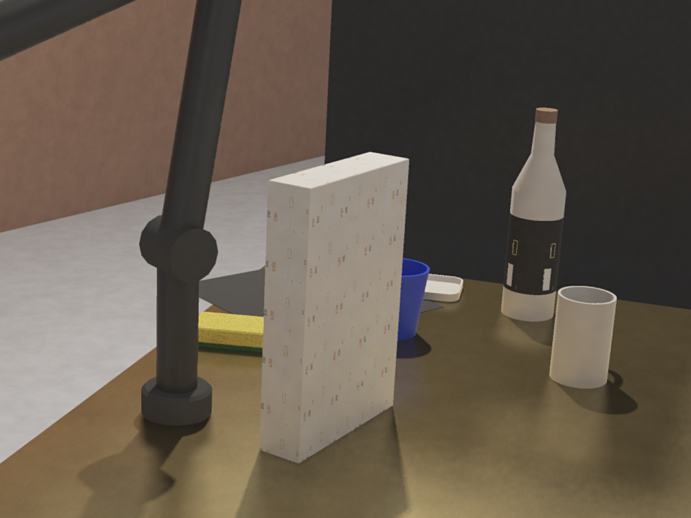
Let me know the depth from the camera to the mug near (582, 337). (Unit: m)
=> ~1.5 m
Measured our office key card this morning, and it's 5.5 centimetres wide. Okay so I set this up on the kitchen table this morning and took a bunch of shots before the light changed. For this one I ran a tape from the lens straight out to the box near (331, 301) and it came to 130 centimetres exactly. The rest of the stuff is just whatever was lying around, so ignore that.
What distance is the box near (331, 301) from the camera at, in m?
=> 1.3 m
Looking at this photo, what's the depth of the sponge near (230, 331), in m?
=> ~1.62 m
